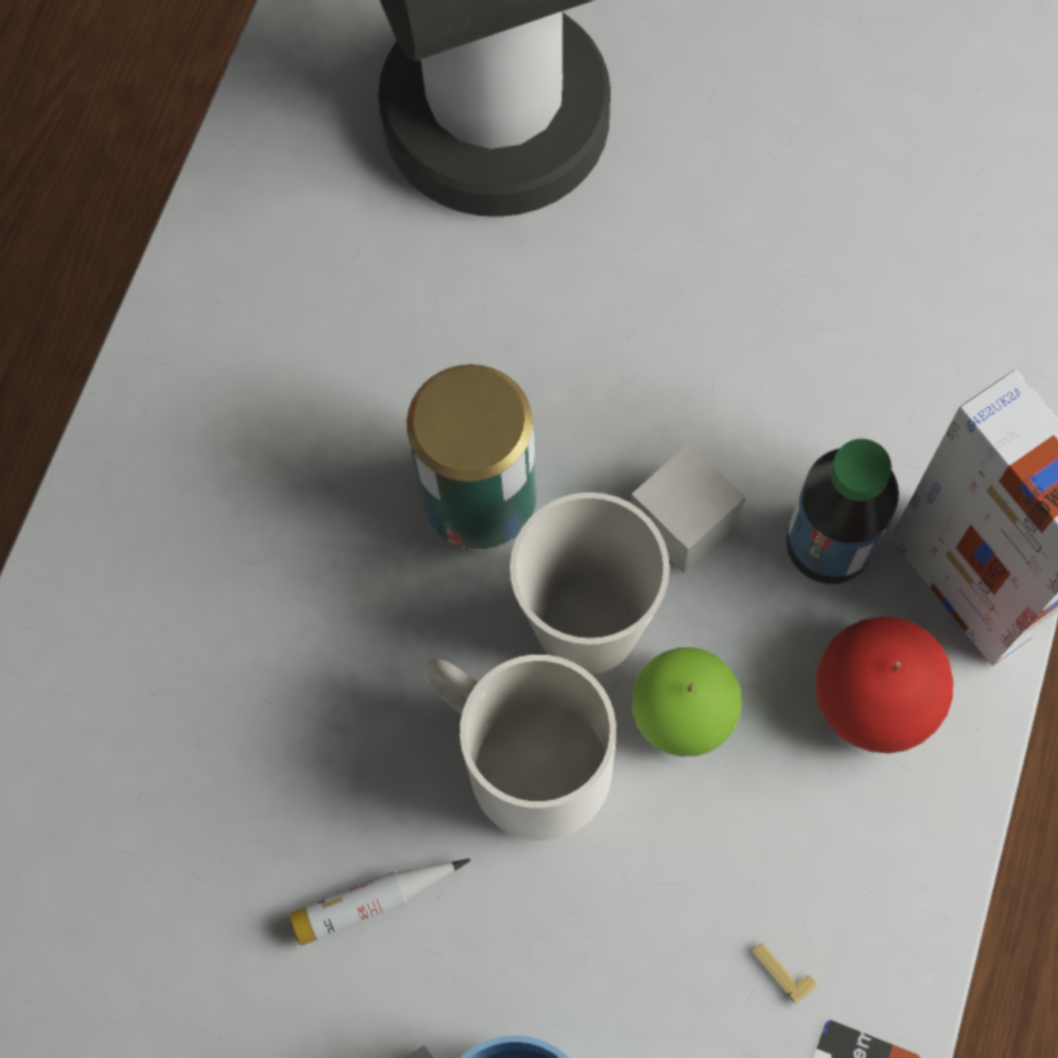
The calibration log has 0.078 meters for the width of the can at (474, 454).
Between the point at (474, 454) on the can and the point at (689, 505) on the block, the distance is 0.176 meters.
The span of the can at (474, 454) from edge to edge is 0.078 meters.
